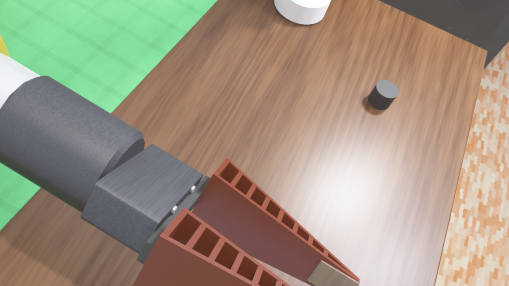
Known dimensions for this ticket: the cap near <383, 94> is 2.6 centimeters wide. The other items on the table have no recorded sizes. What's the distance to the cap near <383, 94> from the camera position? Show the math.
Actual size ≈ 2.6 cm (from the question)
Opposite edges: (373, 88), (392, 101)
Size in the image = √((392 − 373)² + (101 − 88)²) = 23 px
Focal length ≈ 520 px
Depth = focal length × actual size / size in the image = 520 × 2.6 / 23 = 58.8 cm
